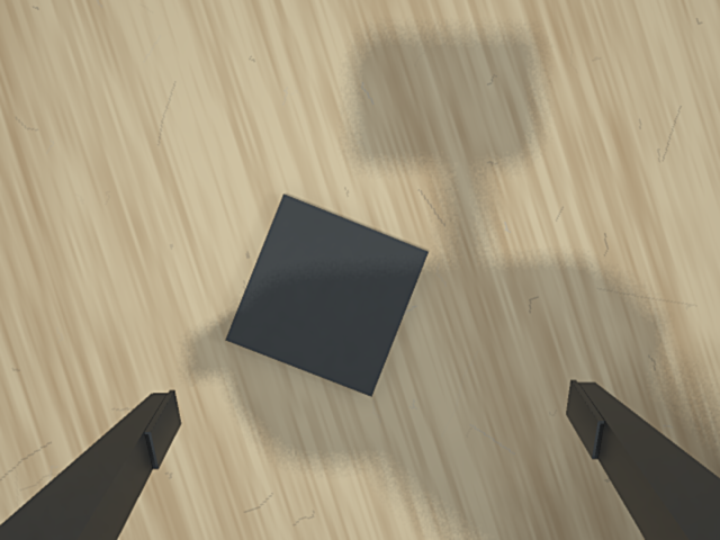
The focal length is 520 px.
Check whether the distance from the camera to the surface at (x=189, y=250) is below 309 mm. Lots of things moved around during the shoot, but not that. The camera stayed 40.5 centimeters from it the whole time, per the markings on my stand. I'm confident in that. no
